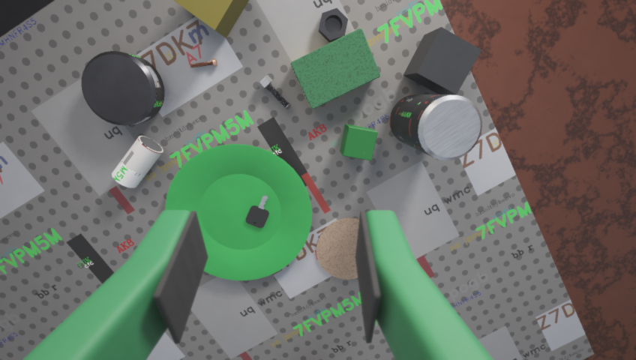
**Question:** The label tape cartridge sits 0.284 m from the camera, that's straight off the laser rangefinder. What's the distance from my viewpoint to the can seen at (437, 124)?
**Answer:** 0.337 m

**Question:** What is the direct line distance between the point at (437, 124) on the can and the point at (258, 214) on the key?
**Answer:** 0.264 m

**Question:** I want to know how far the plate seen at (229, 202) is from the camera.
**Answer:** 0.468 m

